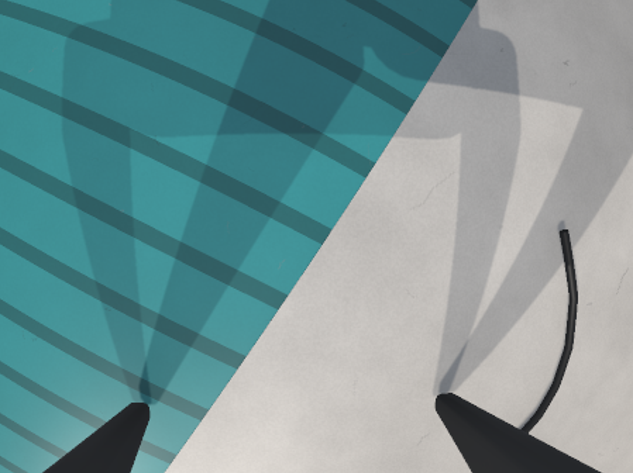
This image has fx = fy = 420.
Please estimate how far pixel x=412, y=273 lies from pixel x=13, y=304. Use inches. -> Somewhere around 5 inches.
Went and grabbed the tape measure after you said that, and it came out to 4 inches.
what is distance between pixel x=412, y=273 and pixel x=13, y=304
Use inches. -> According to the information above, 4 inches.
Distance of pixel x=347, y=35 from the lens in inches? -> The depth is 4 inches.
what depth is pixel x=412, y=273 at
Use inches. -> Depth: 4 inches.
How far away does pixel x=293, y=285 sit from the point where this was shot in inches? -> That's 4 inches.
